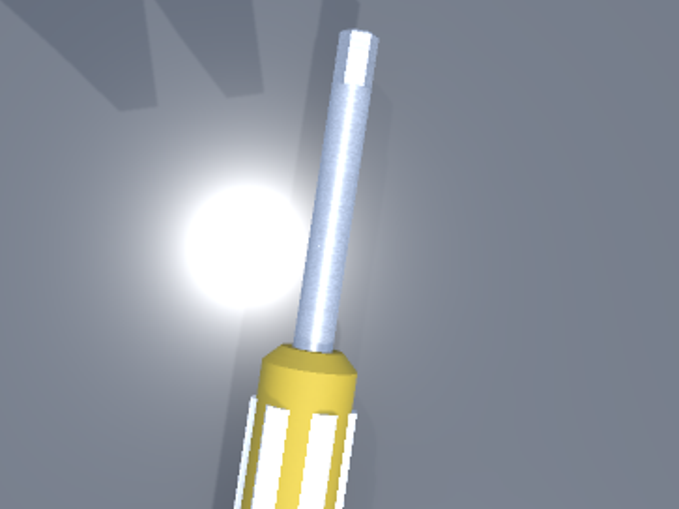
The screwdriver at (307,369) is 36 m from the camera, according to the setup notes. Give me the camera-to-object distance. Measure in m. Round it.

Roughly 0.18 m. The 36 m figure must have the wrong number or unit.

